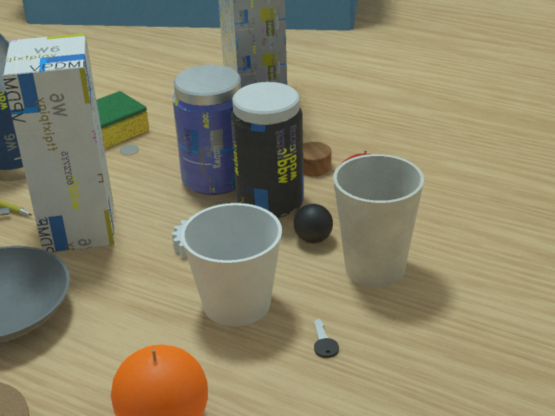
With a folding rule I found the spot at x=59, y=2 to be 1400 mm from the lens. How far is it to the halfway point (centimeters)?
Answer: 70 cm.
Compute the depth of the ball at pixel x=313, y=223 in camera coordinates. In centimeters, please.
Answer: Roughly 89.4 cm.
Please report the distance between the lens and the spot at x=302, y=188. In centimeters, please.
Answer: Roughly 96 cm.
